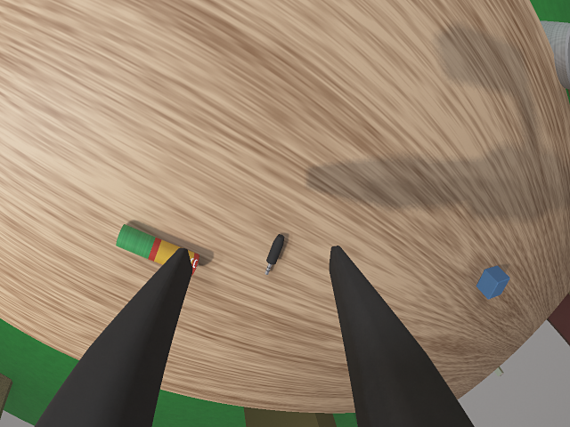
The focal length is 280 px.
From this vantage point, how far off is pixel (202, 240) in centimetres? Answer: 21.2 cm, roughly.
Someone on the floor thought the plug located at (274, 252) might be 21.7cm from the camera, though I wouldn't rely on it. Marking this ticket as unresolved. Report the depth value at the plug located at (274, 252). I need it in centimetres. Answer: The plug located at (274, 252) sits about 22 cm away.
